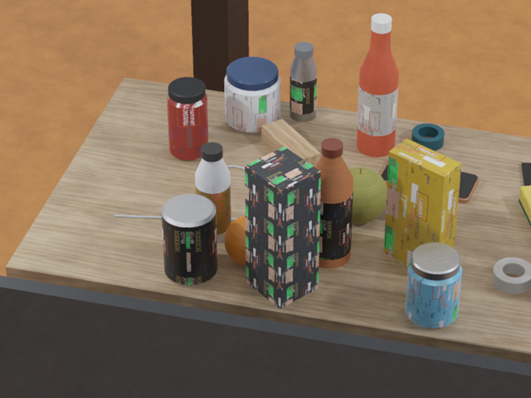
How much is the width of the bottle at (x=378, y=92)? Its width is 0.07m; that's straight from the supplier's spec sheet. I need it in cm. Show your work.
True size ~ 7.0 cm (your figure)
No estimate is needed, so the answer is 7.0 cm.
